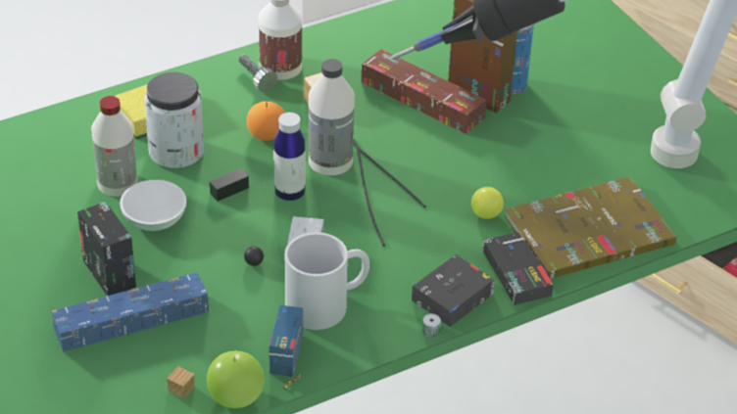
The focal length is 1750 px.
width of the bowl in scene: 0.09 m
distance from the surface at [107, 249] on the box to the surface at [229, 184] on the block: 0.27 m
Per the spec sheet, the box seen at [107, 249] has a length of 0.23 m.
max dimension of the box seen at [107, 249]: 0.23 m
